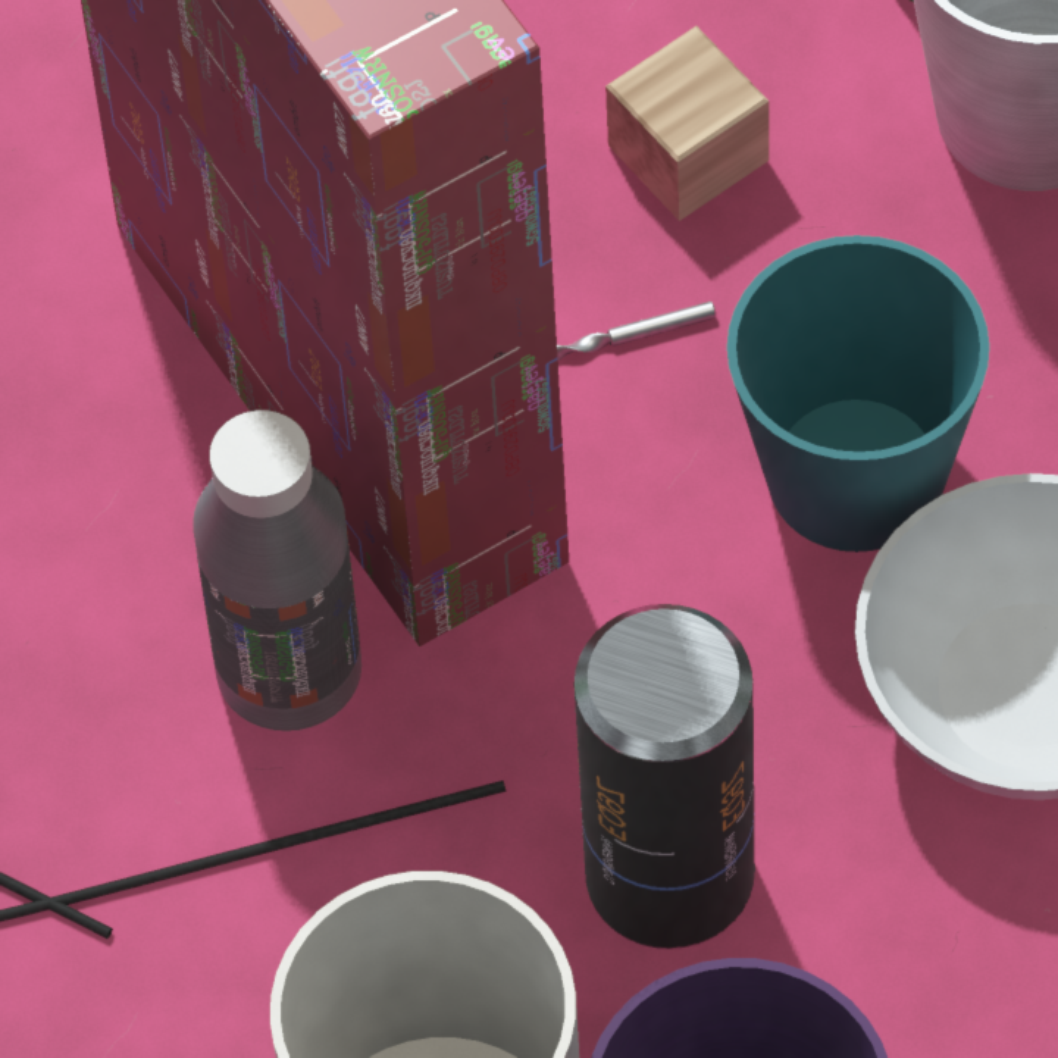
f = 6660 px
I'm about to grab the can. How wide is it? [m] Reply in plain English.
Around 0.05 m, I'd say.
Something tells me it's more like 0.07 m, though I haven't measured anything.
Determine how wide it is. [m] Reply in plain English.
0.05 m, roughly.
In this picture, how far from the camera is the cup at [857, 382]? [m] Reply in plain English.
2.17 m.
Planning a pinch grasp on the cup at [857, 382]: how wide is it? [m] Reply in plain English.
About 0.08 m across.
